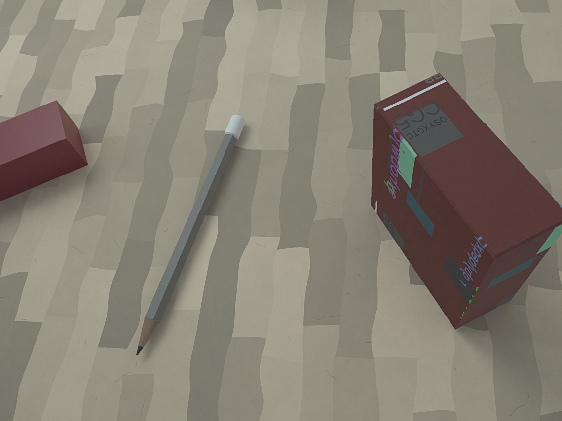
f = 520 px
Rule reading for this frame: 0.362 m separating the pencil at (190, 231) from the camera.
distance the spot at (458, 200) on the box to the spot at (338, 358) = 0.133 m.
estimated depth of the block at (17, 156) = 0.384 m.
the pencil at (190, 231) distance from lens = 0.362 m.
